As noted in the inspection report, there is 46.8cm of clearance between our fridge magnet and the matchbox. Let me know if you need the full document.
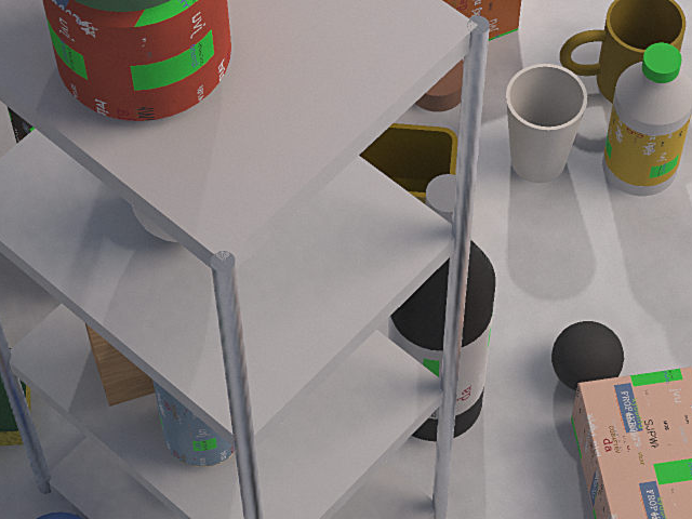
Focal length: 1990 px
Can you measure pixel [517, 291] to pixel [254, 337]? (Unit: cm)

52.9cm

